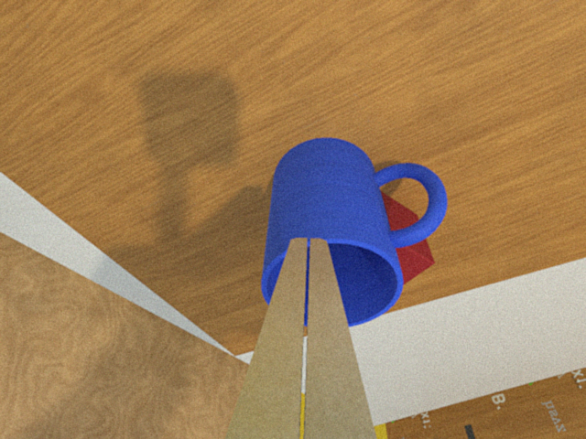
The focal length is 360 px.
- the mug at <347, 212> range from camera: 192 millimeters
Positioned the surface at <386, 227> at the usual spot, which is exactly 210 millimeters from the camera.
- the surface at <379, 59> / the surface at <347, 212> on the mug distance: 102 millimeters
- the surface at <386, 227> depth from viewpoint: 210 millimeters
